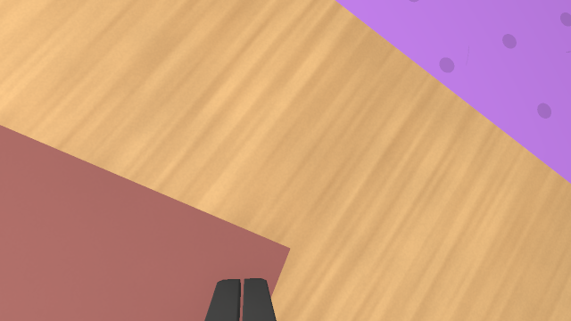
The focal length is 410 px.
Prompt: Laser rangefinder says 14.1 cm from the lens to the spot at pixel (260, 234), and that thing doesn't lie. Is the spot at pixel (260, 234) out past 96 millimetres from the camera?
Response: yes

